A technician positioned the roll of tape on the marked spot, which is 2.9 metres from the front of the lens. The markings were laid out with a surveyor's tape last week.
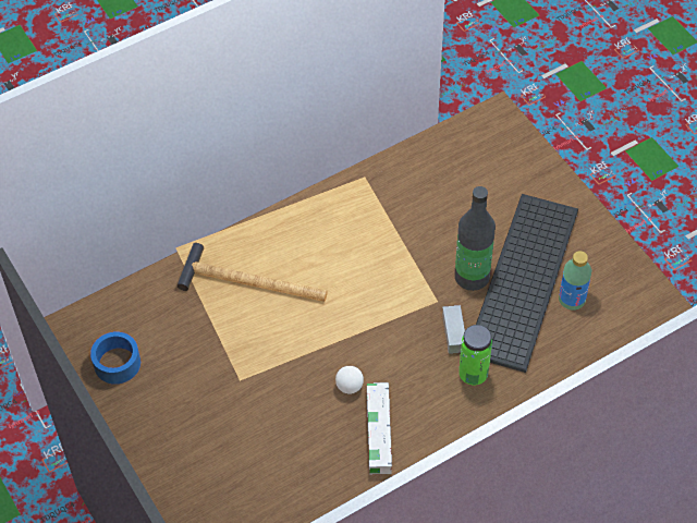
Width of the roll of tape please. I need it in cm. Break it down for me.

Distance from the camera ≈ 290.0 cm (given)
Opposite edges: (92, 363), (139, 352)
Apparent size = √((139 - 92)² + (363 - 352)²) = 48 px
Focal length ≈ 1560 px
Actual size = distance from the camera × apparent size / focal length = 290.0 × 48 / 1560 = 8.9 cm
